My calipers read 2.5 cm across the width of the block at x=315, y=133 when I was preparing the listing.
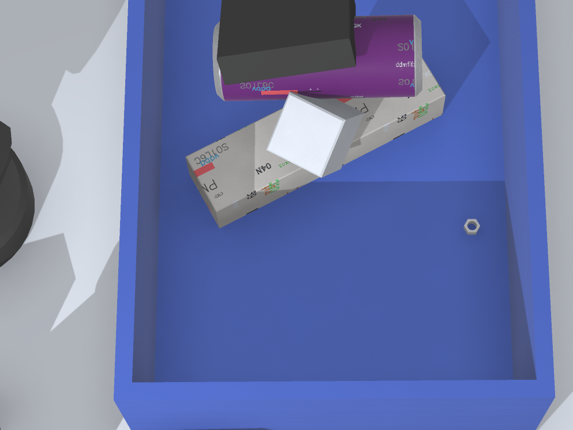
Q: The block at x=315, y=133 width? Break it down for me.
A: Physical size ≈ 2.5 cm (as stated)
So the width is 2.5 cm.
